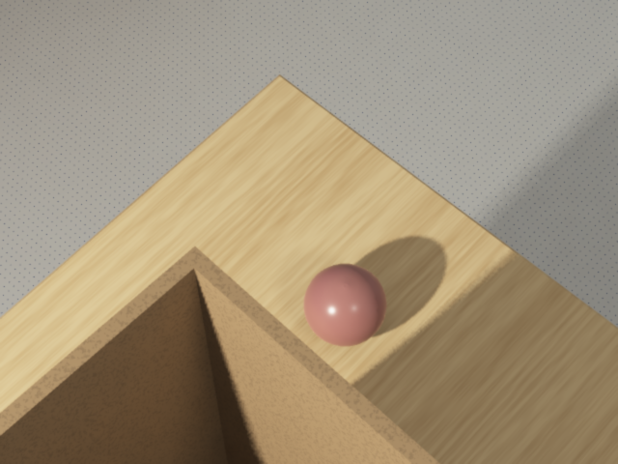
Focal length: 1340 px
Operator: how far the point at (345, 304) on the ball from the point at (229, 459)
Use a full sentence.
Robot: The 3D distance between the point at (345, 304) on the ball and the point at (229, 459) comes to 3.8 inches.
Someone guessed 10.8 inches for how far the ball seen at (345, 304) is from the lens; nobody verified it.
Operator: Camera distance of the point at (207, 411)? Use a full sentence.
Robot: Along the camera's viewing axis, the point at (207, 411) is 20.4 inches out.
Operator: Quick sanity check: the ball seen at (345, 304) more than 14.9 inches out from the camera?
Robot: yes
